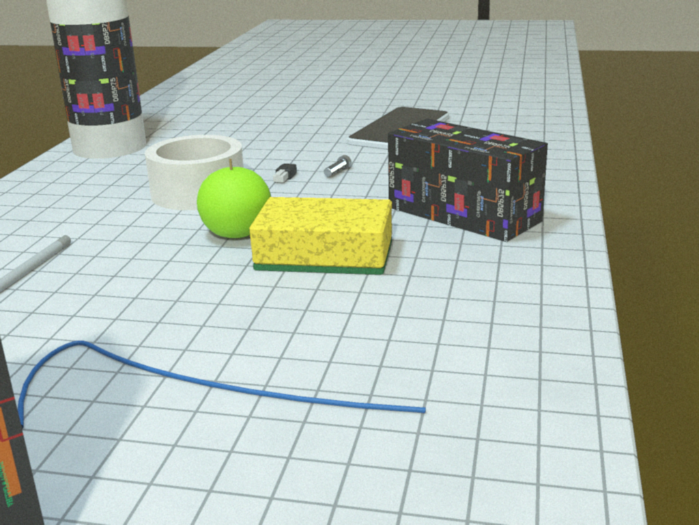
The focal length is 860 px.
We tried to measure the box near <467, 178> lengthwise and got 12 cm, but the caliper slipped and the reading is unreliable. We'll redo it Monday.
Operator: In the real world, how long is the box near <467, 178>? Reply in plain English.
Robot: Somewhere around 14.8 cm.
